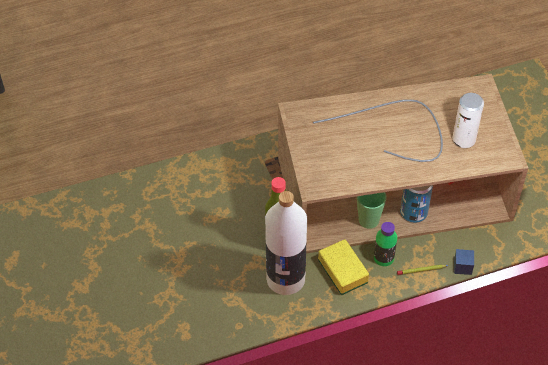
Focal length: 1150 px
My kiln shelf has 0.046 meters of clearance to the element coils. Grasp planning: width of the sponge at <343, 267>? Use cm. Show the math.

Depth ≈ 258.1 cm
Edge pixels: (329, 276), (357, 257)
Size in pixels = sqrt((357 - 329)^2 + (276 - 257)^2) = 34 px
Actual size = depth * size in pixels / focal length = 258.1 * 34 / 1150 = 7.6 cm
